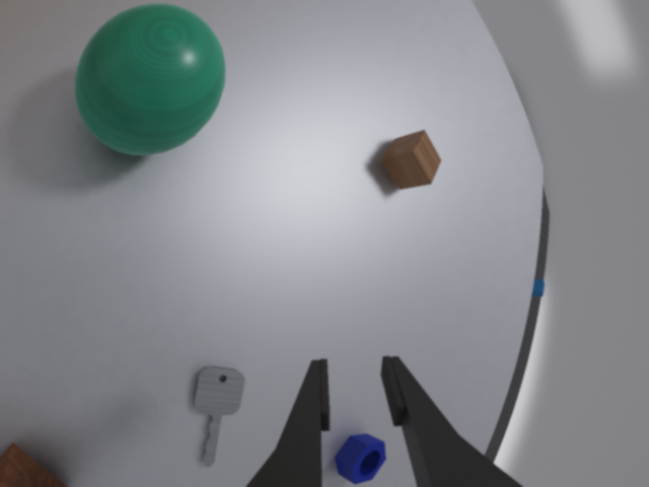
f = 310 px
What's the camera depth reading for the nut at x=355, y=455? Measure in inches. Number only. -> 6.7
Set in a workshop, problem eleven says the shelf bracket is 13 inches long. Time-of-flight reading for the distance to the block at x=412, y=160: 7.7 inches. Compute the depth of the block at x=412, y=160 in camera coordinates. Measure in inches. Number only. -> 7.7
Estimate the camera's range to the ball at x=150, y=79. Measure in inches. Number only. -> 2.7
